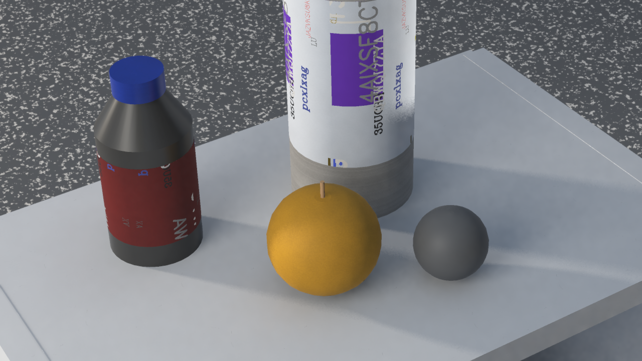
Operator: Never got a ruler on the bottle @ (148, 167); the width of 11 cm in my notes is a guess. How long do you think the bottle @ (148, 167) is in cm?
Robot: Approx. 12.4 cm.
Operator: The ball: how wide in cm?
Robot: Approx. 4.2 cm.
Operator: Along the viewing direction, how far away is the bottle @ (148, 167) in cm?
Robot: Approx. 77.2 cm.
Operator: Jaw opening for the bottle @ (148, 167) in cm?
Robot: Approx. 5.4 cm.
